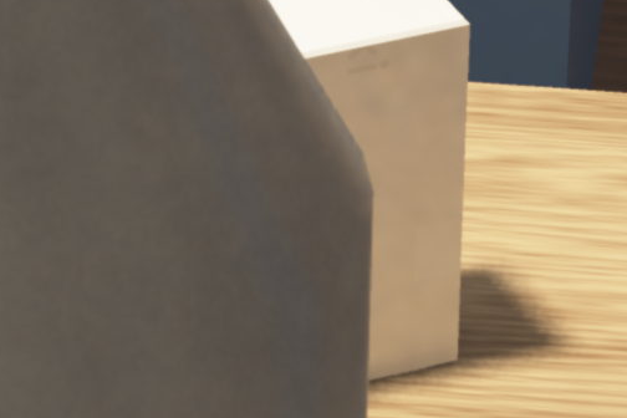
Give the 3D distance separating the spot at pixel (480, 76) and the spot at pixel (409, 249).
~1092 millimetres.
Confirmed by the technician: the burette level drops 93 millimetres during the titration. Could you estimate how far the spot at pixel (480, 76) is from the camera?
~1991 millimetres.
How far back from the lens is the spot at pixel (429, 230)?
~901 millimetres.
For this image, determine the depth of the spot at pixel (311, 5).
~886 millimetres.
